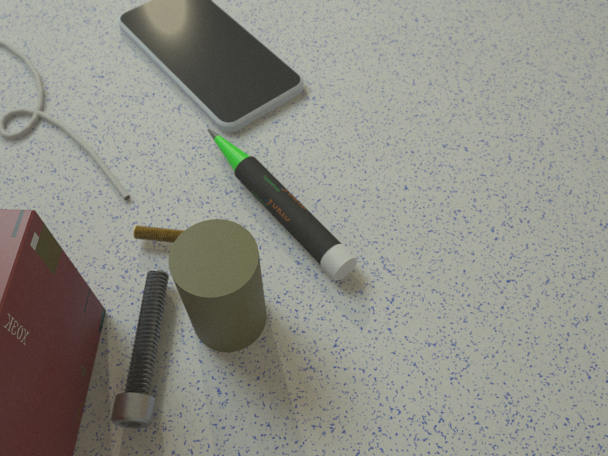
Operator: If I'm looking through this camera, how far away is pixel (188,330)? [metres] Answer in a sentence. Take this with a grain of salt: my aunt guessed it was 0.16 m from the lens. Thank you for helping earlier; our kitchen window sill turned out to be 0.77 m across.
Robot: Measured from the camera, pixel (188,330) is 0.29 m away.
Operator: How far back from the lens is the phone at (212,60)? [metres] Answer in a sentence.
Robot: The phone at (212,60) sits 0.39 m from the camera.
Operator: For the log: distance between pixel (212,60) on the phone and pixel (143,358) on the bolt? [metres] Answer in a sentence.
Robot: The segment joining pixel (212,60) on the phone and pixel (143,358) on the bolt has a length of 0.22 m.
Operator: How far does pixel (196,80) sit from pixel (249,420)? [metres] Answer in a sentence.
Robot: The Euclidean distance from pixel (249,420) to pixel (196,80) measures 0.23 m.
